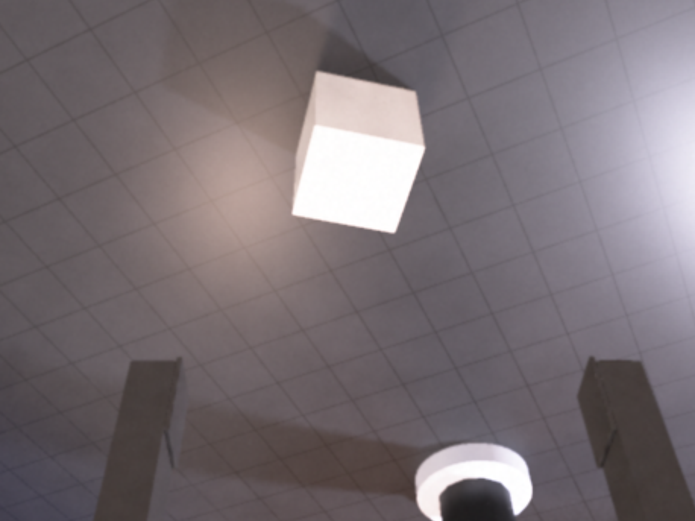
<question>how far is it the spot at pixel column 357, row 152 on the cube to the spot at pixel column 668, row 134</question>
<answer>roughly 187 mm</answer>
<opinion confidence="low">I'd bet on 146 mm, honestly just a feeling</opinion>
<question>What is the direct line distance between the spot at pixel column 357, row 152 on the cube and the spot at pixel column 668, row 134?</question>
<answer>roughly 187 mm</answer>
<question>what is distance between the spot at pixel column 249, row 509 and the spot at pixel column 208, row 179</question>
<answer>roughly 340 mm</answer>
